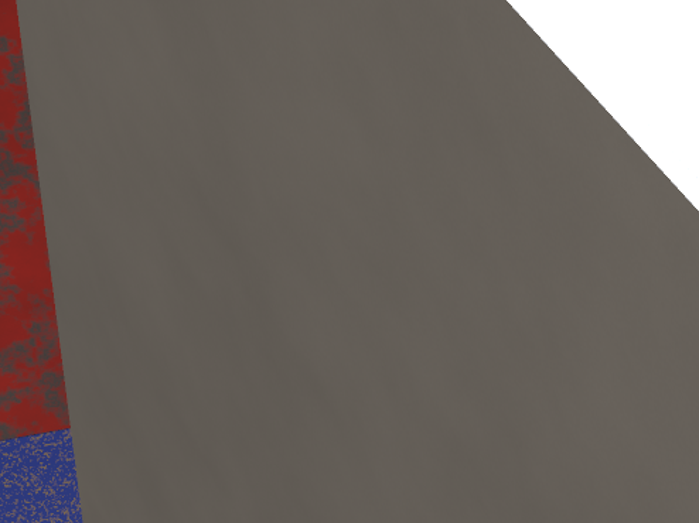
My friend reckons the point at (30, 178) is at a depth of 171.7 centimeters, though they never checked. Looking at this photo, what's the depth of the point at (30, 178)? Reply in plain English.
The z-distance from the camera to the point at (30, 178) is 210 centimeters.

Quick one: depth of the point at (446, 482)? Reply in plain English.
Relative to the camera, the point at (446, 482) sits at a depth of 63.7 centimeters.

